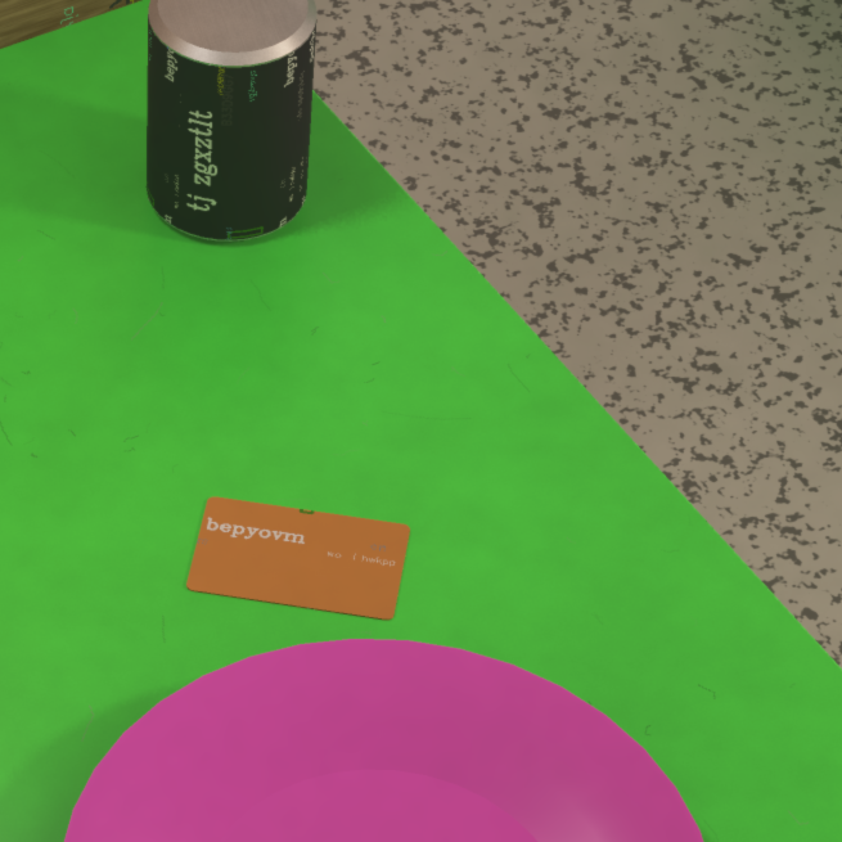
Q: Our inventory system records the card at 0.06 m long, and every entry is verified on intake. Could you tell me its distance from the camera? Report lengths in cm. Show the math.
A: Actual span = 6.0 cm, as given
Edge pixels: (196, 542), (401, 573)
Apparent span = sqrt((401 - 196)**2 + (573 - 542)**2) = 207 px
Focal length ~ 3290 px
Distance = focal length * actual span / apparent span = 3290 * 6.0 / 207 = 95.4 cm
